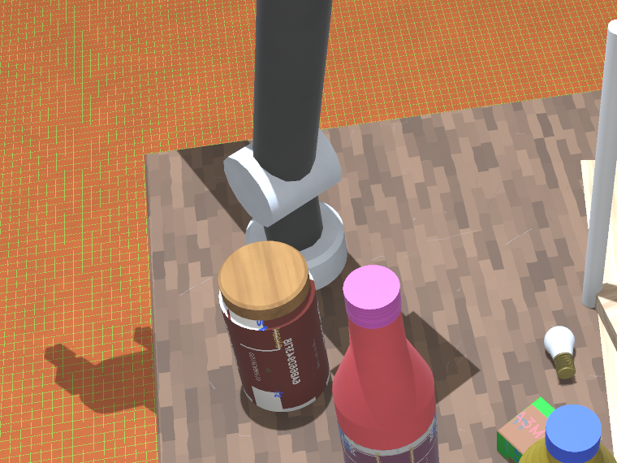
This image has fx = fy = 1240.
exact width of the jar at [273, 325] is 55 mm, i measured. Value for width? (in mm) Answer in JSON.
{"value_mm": 55}
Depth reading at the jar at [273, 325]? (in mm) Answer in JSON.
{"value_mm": 723}
